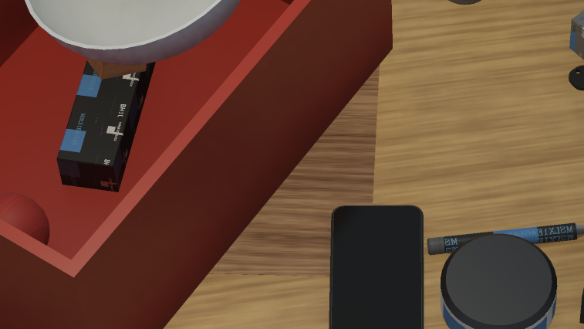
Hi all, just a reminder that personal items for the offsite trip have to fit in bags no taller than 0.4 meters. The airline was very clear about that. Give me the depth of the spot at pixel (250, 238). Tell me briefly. Approximately 1.84 meters.
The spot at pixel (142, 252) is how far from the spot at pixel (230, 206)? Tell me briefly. Roughly 0.12 meters.
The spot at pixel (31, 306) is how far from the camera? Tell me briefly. 1.71 meters from the camera.
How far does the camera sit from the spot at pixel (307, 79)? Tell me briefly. About 1.81 meters from the camera.
